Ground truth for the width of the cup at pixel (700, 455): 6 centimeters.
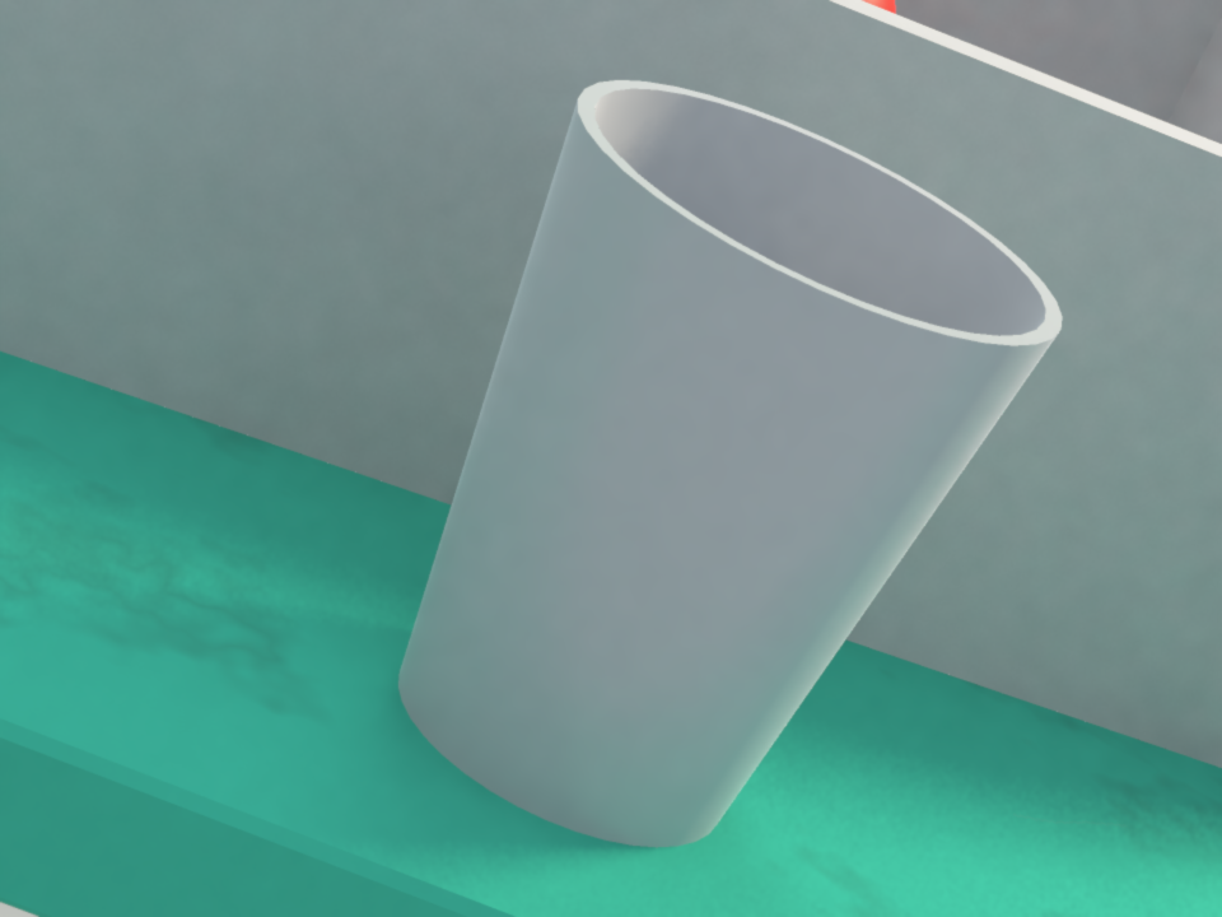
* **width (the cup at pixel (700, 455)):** 6 centimeters
